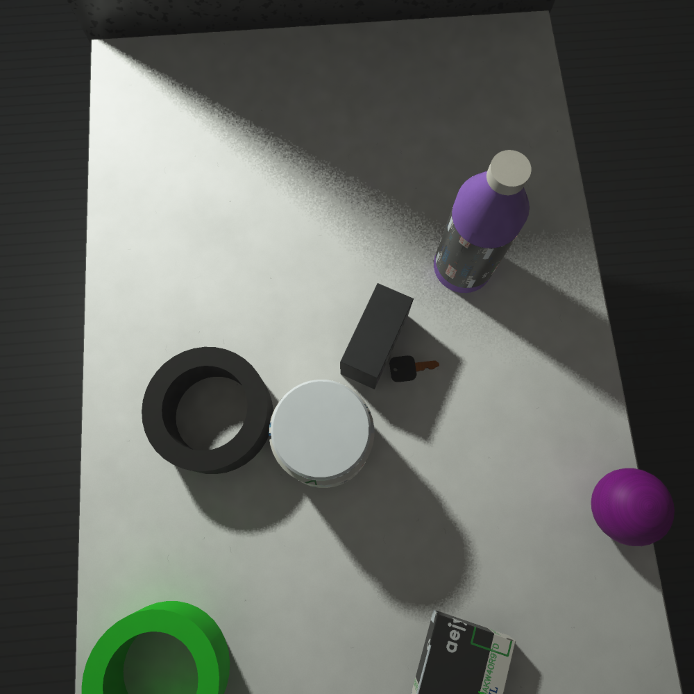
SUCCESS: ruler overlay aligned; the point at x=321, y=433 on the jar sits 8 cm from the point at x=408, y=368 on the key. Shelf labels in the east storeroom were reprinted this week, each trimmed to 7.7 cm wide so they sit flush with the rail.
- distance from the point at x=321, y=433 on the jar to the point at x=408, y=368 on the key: 8 cm
